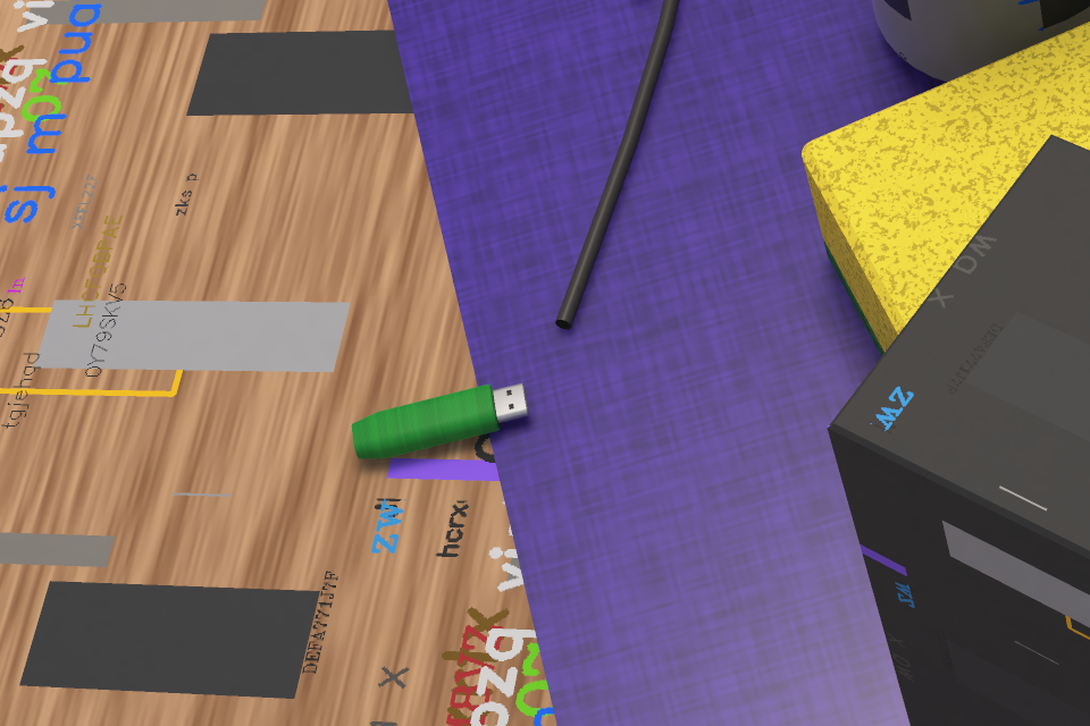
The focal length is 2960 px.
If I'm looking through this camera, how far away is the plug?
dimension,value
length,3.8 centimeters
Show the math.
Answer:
Physical span ≈ 3.8 cm (given)
Endpoints: (353, 442), (526, 399)
Span in the image = √((526 - 353)² + (442 - 399)²) = 178 px
Depth = focal length · physical span / span in the image = 2960 · 3.8 / 178 = 63.2 cm
